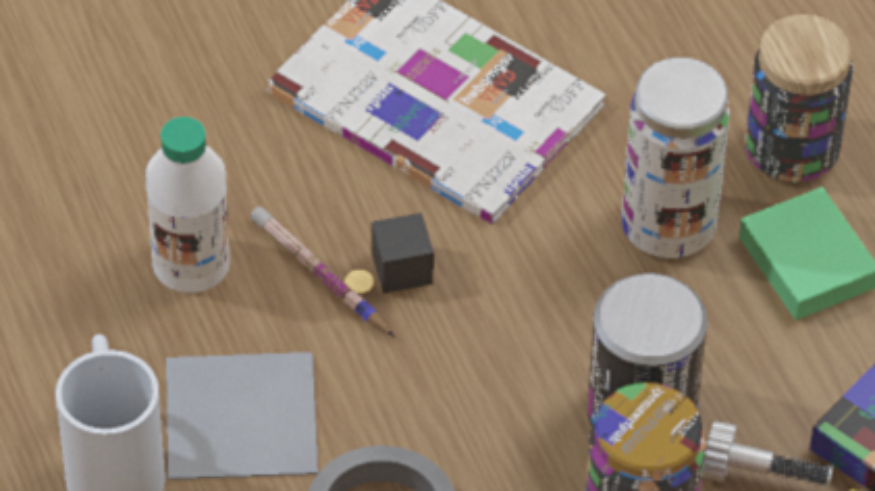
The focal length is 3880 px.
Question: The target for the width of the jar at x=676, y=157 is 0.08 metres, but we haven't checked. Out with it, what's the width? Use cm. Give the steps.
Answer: Depth: about 260.4 cm
Edge pixels: (628, 153), (721, 162)
Size in the image = sqrt((721 - 628)^2 + (162 - 153)^2) = 93 px
Physical size = depth * size in the image / focal length = 260.4 * 93 / 3880 = 6.2 cm
